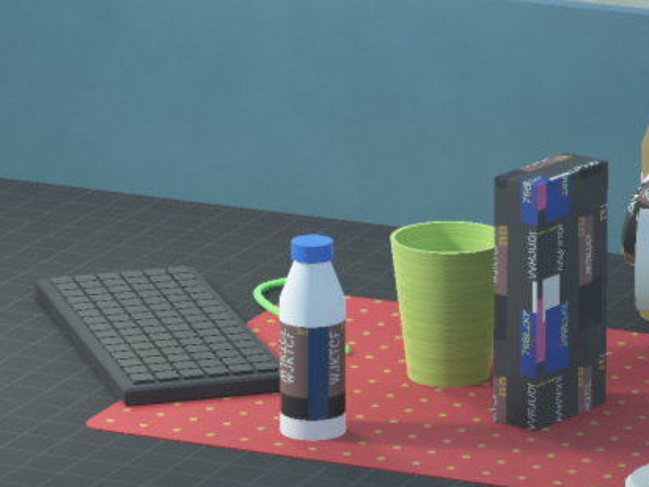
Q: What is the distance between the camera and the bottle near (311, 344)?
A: Approximately 3.69 m.
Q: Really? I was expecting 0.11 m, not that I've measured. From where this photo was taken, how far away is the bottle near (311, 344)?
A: Approximately 3.69 m.
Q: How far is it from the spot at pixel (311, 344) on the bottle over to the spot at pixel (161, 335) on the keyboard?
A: Approximately 0.24 m.
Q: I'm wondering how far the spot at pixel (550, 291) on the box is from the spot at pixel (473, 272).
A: Approximately 0.1 m.
